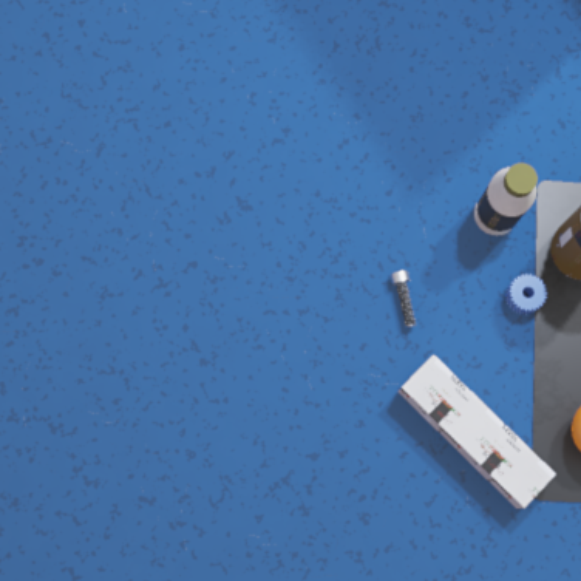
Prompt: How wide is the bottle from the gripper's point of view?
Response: 4.3cm

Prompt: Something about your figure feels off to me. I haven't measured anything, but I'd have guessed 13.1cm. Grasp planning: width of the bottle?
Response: 4.3cm

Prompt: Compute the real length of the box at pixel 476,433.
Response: 16.5cm

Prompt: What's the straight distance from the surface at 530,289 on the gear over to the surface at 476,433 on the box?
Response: 16.3cm

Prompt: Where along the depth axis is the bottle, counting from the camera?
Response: 97.9cm

